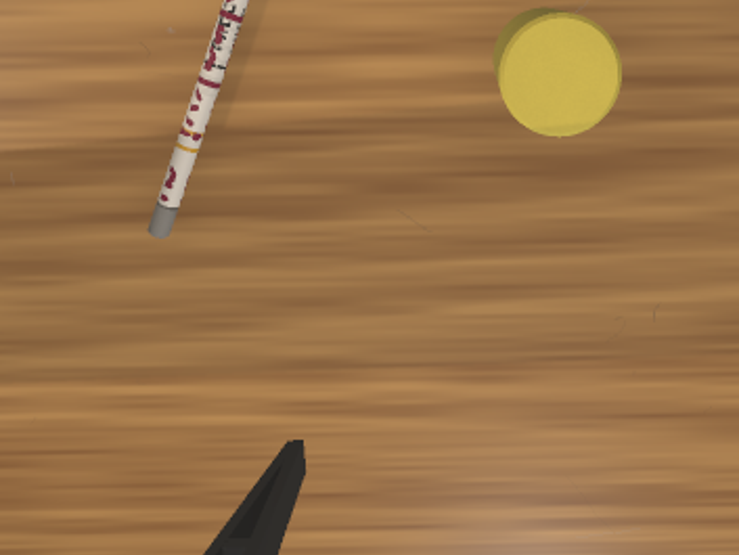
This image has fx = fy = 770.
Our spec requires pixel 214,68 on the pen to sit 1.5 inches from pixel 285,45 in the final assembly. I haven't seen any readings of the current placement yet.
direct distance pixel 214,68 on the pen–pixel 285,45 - 1 inch
